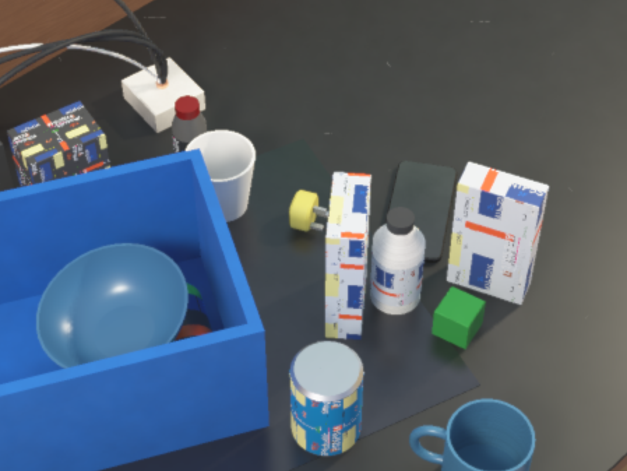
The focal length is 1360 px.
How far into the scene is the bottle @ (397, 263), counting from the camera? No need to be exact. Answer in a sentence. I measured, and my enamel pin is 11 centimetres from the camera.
It's 148 centimetres away.

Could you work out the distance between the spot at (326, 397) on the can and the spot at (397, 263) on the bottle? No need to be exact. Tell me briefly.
About 20 centimetres.

